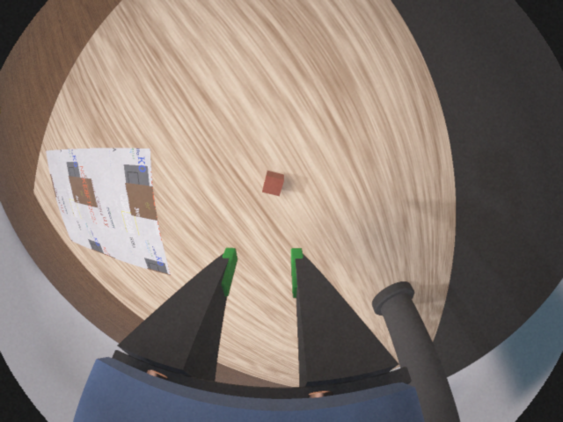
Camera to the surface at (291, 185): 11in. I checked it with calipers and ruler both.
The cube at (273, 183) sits 9.9in from the camera.
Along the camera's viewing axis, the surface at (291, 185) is 11in out.
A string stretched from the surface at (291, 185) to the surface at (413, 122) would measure 8.5in.
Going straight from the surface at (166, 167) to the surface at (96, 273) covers 20.3in.
